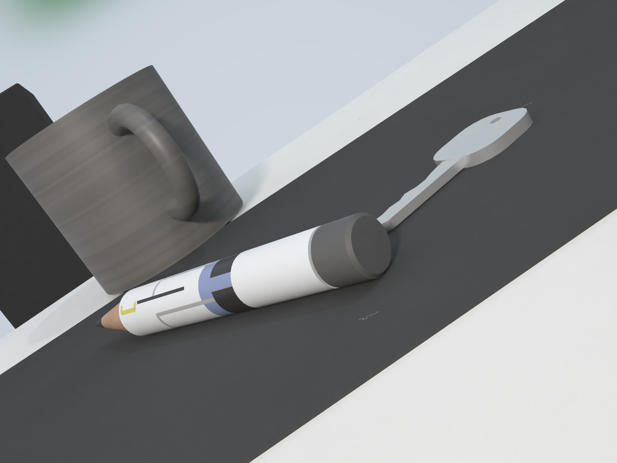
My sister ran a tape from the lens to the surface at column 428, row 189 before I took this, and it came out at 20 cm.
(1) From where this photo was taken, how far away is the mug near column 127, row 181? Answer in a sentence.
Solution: That's 31.2 cm.
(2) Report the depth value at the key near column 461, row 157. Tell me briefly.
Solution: 20.5 cm.
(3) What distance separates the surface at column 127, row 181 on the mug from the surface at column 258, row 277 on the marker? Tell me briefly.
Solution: 14.6 cm
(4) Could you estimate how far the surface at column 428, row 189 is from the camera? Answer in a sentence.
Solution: The depth is 20 cm.
